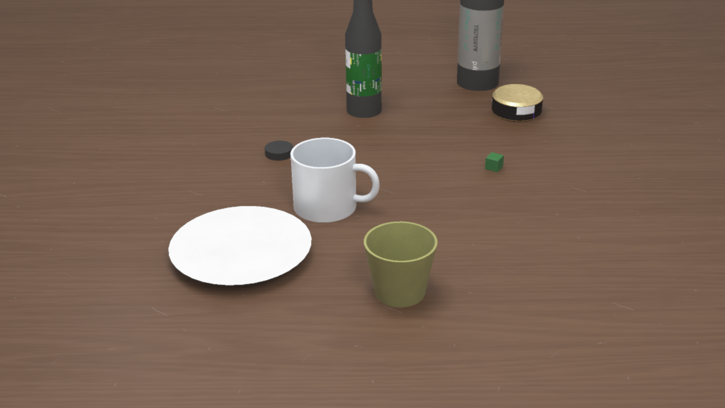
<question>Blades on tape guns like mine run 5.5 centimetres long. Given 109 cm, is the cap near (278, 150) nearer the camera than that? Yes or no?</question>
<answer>no</answer>
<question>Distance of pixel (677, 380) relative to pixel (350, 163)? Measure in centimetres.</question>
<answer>51.2</answer>
